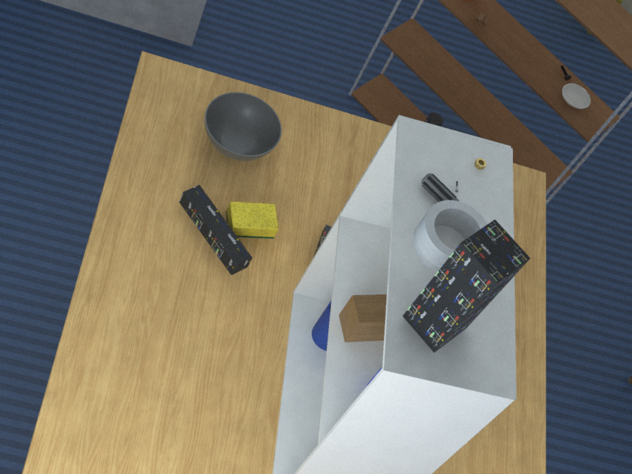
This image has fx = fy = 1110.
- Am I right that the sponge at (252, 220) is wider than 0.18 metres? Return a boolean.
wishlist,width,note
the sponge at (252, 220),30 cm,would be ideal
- false
